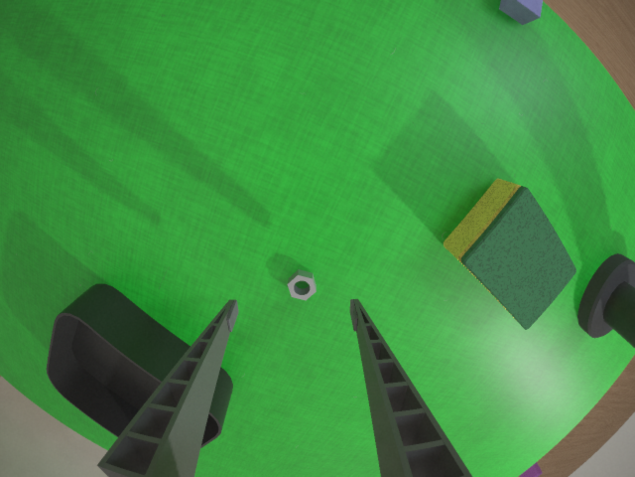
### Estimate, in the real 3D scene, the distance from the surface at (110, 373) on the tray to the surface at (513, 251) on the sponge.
approx 34.7 cm

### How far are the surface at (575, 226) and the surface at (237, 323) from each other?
I'd say 28 cm.

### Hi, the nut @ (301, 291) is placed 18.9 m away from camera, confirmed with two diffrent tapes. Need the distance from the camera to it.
That 18.9 m doesn't fit this picture. I'd estimate 18.9 cm.

